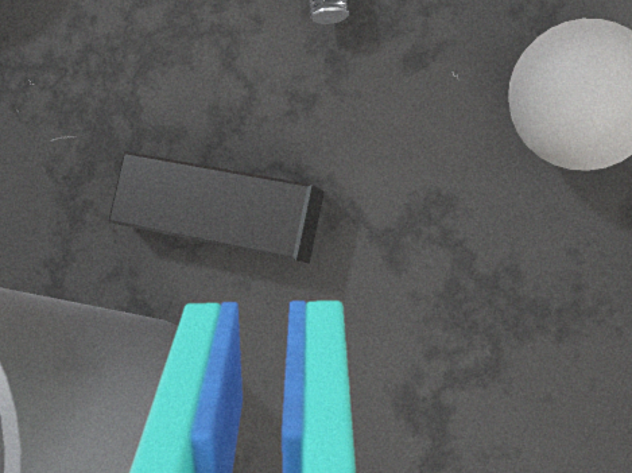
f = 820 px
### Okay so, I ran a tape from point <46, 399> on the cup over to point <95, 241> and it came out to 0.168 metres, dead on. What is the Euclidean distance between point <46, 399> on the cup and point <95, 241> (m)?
0.168 metres

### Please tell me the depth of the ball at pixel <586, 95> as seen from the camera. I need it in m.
about 0.266 metres

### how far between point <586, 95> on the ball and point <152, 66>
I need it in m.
about 0.197 metres

